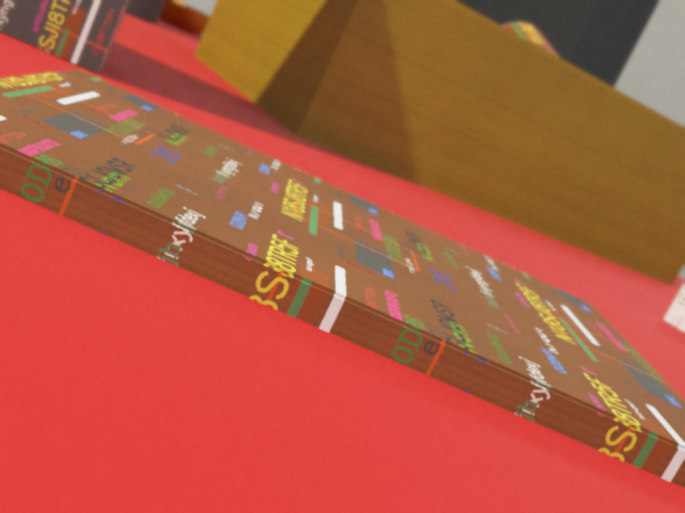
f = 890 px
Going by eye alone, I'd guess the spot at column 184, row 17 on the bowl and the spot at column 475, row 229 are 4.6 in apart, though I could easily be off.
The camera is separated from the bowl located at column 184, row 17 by 39.4 in.
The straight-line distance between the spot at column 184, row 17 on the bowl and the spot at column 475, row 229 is 23.1 in.
